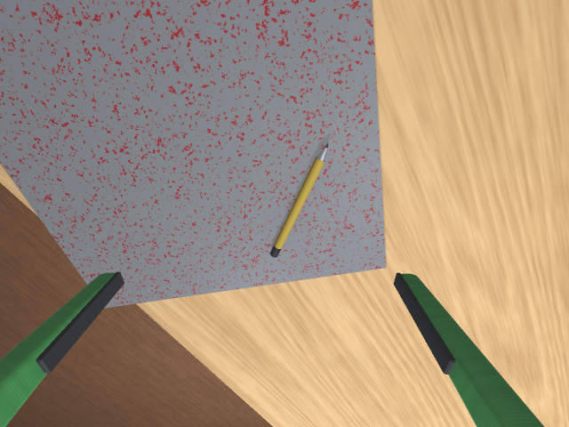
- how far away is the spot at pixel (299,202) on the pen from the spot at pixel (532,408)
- ~454 mm
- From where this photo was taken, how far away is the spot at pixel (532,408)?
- ~341 mm
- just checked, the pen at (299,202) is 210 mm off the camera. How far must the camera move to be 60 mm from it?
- 150 mm
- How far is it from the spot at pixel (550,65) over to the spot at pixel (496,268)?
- ~175 mm
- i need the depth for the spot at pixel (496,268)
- ~243 mm
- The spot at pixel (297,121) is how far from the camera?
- ~190 mm
